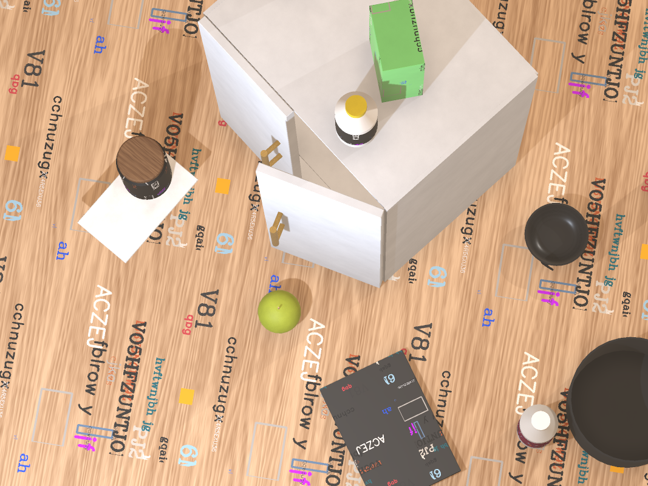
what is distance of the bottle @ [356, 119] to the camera 3.64 meters
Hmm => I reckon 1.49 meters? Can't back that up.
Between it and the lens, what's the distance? 3.64 meters
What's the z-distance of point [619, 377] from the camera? 4.28 meters
